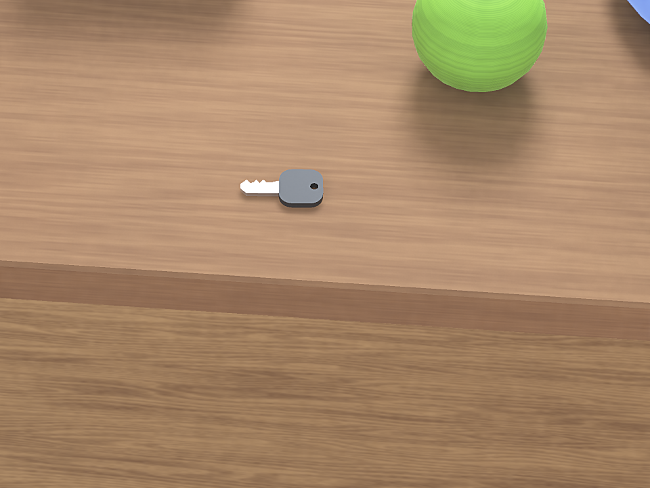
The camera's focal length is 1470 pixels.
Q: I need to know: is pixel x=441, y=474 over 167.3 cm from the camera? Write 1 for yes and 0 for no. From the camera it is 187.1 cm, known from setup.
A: 1
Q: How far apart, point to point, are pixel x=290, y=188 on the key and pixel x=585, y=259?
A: 17.8 cm
